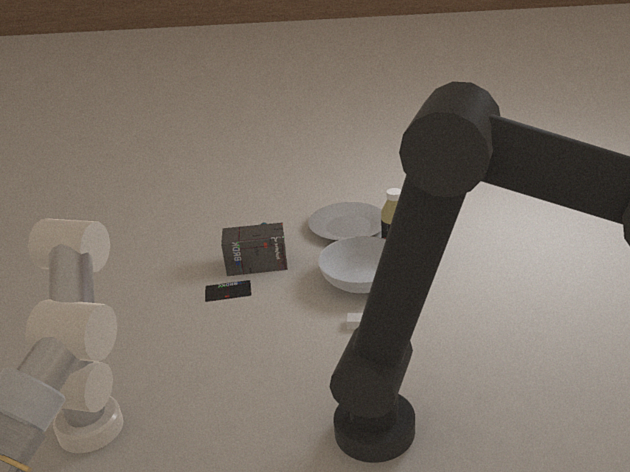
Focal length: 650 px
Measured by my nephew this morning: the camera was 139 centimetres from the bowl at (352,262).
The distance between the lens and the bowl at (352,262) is 139 centimetres.
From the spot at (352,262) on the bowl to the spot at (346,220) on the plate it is 20 centimetres.
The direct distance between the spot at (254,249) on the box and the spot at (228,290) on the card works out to 10 centimetres.
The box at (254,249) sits 135 centimetres from the camera.
